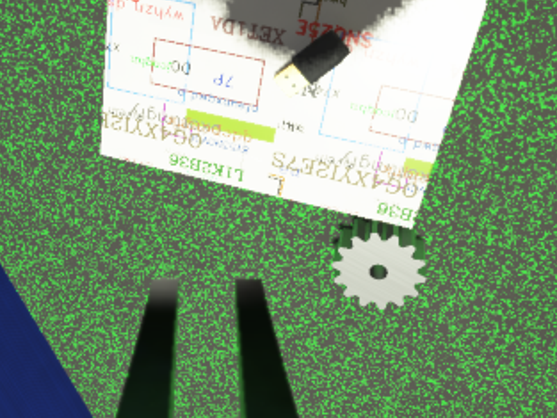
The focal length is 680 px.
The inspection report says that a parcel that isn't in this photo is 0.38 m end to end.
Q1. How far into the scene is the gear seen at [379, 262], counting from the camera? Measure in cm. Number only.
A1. 38.8

